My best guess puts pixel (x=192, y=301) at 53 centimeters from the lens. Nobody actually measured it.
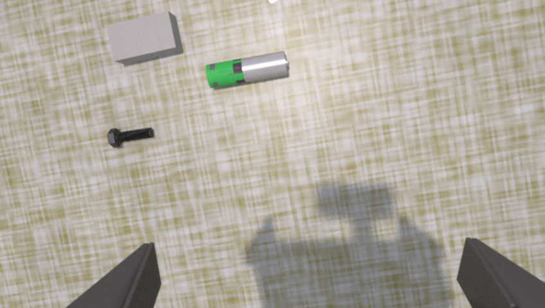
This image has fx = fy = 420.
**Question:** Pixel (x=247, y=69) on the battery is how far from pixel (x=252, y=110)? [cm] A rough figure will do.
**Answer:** Approx. 4 centimeters

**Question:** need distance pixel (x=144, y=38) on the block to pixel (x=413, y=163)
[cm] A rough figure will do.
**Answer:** Approx. 26 centimeters

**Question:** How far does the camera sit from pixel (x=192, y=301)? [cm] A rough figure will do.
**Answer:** Approx. 41 centimeters

